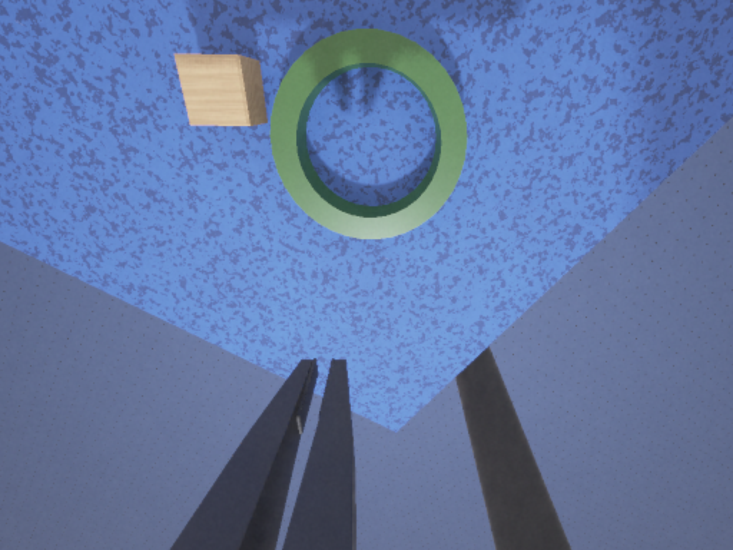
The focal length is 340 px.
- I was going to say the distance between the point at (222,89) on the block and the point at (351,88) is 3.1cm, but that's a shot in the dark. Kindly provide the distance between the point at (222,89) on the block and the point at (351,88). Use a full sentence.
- Measured in 3D, the distance from the point at (222,89) on the block to the point at (351,88) is 6.5cm.
